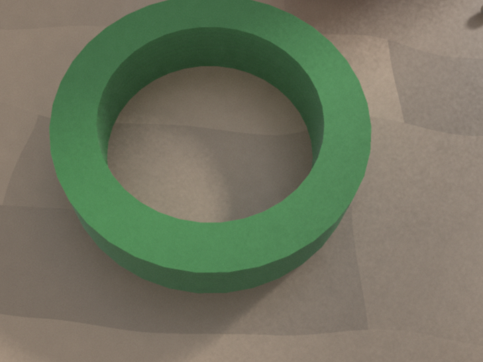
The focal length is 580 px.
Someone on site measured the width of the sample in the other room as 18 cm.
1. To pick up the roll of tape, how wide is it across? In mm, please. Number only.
106
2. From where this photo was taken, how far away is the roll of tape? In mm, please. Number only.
219
